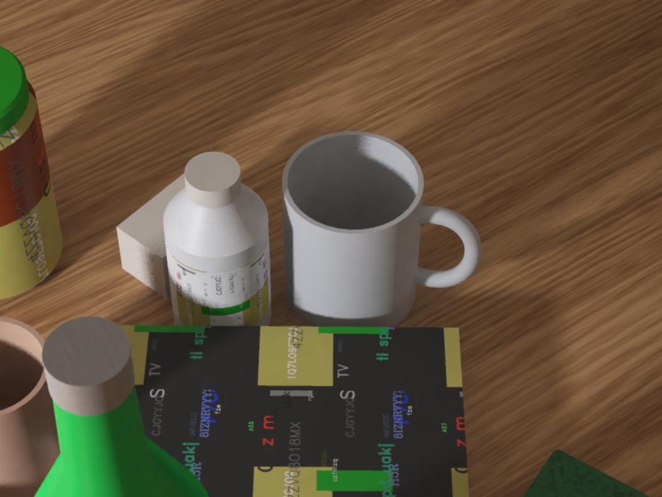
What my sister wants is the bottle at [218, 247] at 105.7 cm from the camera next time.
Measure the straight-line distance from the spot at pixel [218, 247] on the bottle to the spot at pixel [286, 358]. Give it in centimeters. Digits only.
7.8

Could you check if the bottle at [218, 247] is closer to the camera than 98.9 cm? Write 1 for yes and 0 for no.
1

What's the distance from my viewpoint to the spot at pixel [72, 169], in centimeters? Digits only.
100.9

